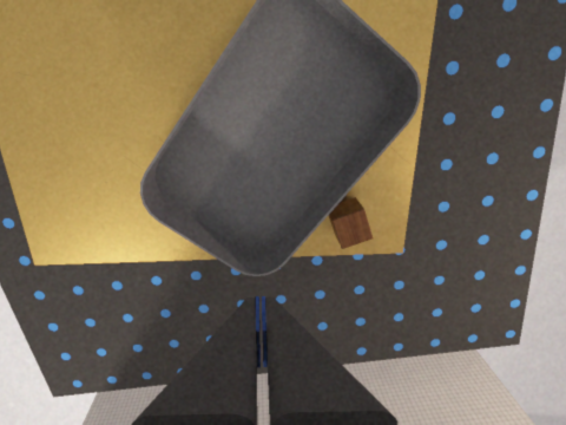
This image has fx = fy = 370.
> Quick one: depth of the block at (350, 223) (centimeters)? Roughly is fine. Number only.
47
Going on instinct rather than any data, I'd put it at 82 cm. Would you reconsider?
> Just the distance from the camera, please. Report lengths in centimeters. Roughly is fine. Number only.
47
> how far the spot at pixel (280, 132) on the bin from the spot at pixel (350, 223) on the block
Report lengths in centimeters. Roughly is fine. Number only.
14
